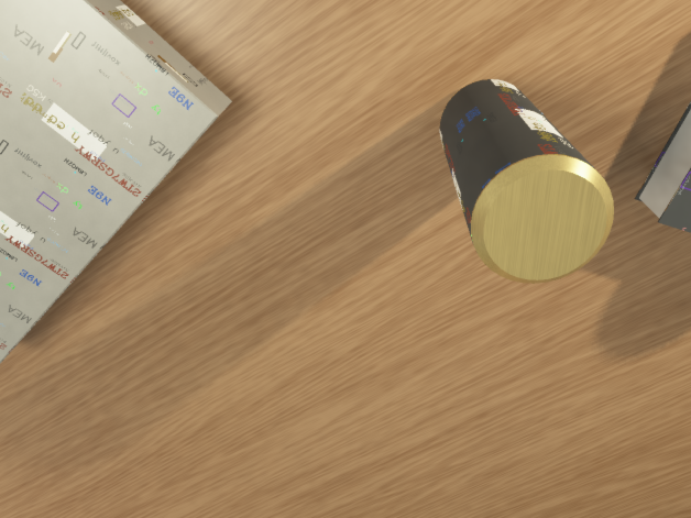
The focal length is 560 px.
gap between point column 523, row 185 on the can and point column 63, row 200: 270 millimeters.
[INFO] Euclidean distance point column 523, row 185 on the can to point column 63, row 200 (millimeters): 270
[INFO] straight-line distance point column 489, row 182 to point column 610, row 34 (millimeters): 169
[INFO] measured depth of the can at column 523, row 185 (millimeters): 207
